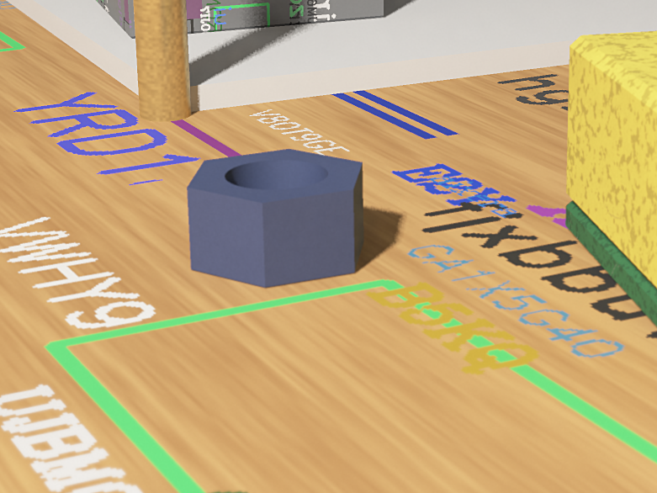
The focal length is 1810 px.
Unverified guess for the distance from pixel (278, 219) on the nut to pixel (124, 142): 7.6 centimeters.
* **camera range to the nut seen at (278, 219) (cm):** 33.8
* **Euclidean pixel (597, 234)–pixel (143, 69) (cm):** 15.2
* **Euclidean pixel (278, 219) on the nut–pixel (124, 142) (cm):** 11.3
